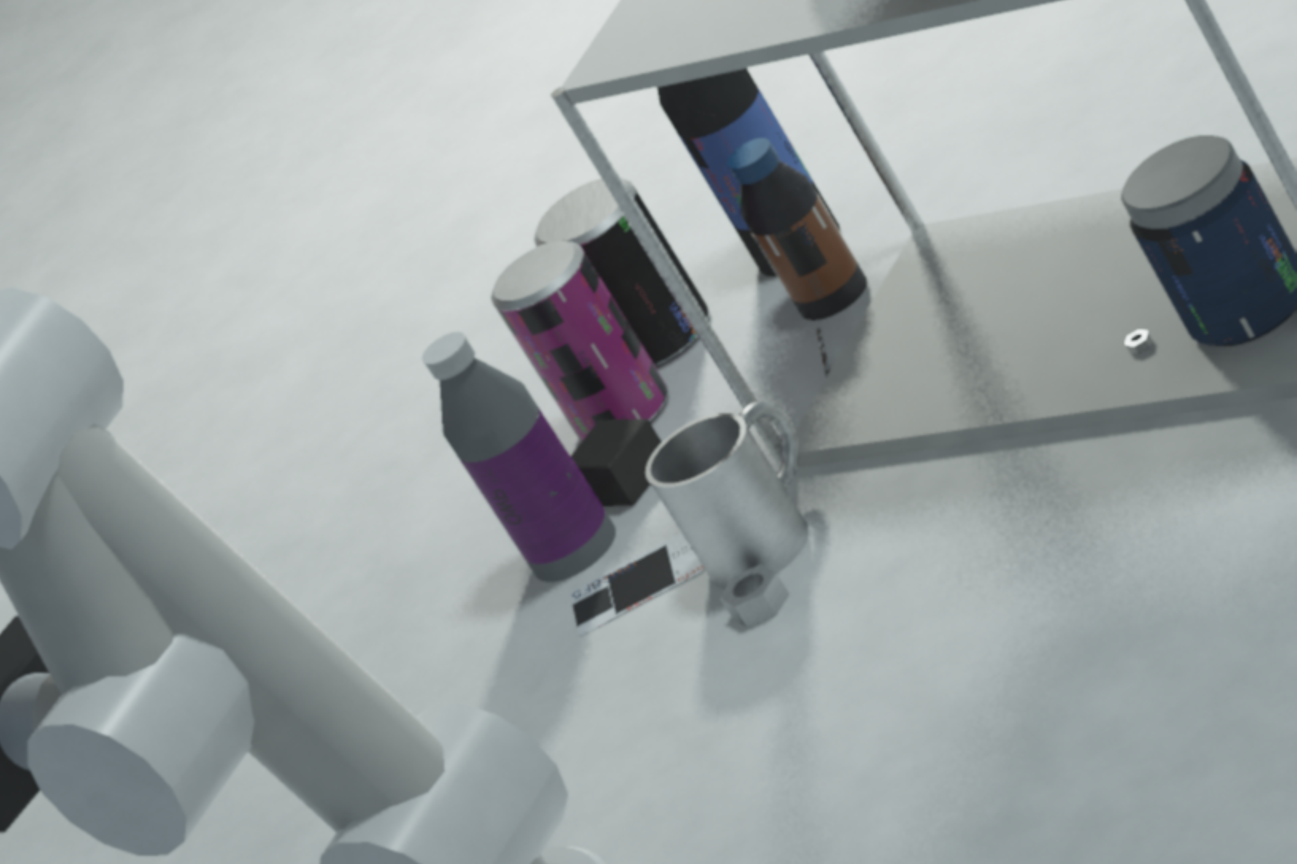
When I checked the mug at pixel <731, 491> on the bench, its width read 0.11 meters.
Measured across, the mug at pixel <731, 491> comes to 0.11 meters.
